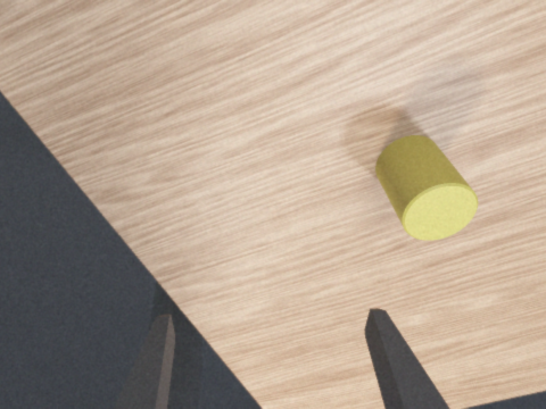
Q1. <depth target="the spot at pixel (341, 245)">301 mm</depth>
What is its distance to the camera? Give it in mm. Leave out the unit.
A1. 301

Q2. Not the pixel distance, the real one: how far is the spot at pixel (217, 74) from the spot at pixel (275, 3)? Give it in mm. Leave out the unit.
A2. 44

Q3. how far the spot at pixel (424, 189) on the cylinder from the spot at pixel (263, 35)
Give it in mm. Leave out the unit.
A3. 110

